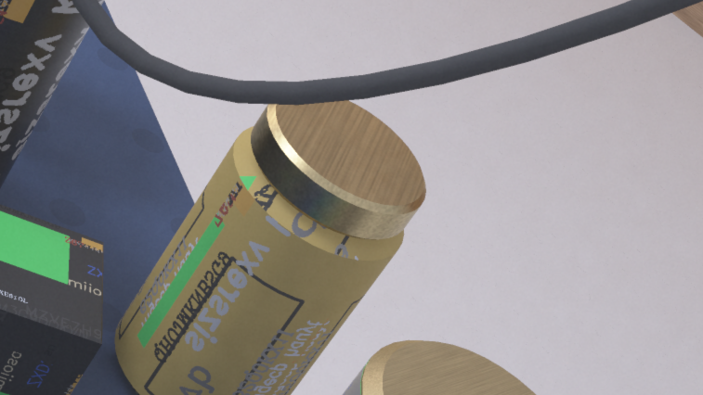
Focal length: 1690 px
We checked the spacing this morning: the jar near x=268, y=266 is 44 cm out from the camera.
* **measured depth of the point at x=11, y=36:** 43.8 cm.
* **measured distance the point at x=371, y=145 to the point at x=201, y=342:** 7 cm.
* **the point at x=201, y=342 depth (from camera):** 45.6 cm.
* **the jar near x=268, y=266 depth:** 44 cm.
